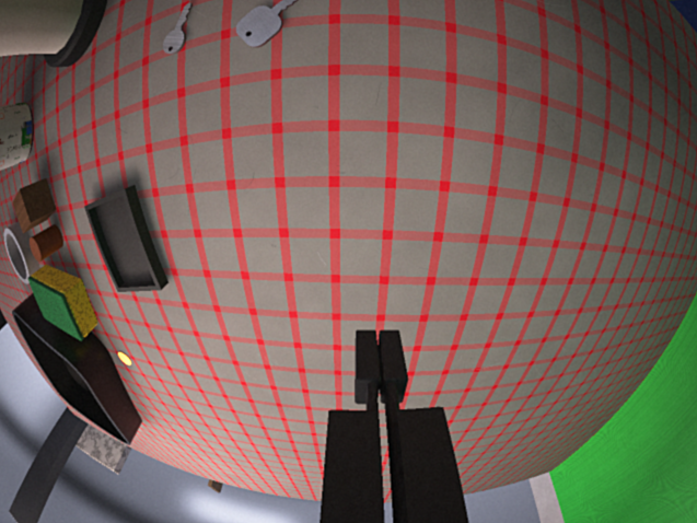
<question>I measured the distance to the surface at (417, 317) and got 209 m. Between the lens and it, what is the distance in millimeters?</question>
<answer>About 209 mm, going by the photo. Is 209 m a typo?</answer>
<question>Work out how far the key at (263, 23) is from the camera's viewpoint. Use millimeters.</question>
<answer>113 mm</answer>
